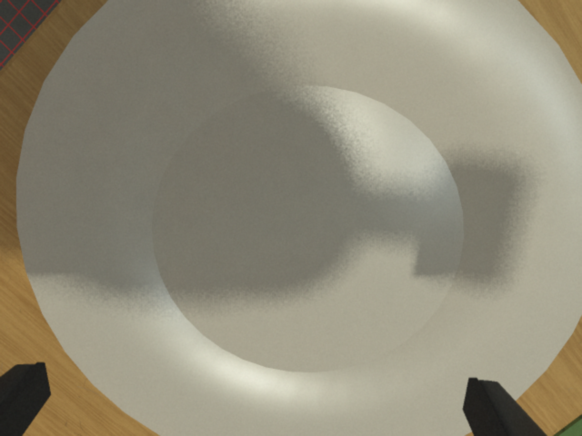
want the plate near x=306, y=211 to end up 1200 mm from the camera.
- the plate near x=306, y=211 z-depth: 167 mm
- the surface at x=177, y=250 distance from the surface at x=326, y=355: 72 mm
